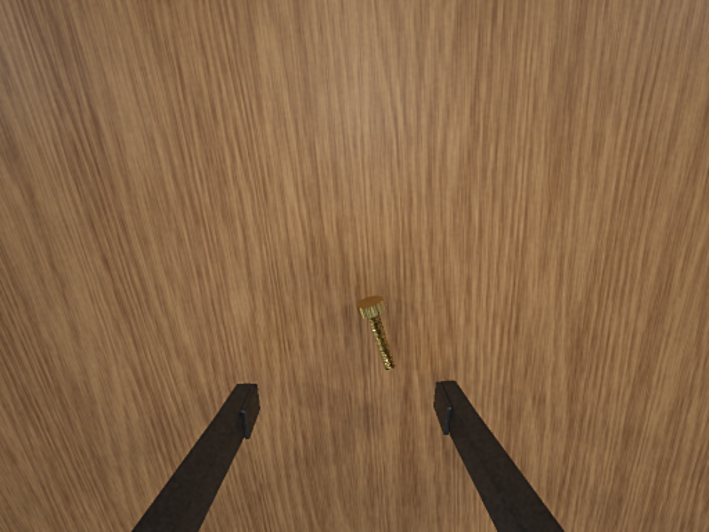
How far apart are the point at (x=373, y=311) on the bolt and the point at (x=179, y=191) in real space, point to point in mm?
92mm.
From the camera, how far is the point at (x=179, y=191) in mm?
119mm.
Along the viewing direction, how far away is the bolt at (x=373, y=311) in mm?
119mm.
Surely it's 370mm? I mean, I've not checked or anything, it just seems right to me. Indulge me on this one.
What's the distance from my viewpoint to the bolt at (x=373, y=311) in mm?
119mm.
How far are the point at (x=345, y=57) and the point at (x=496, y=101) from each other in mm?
58mm.
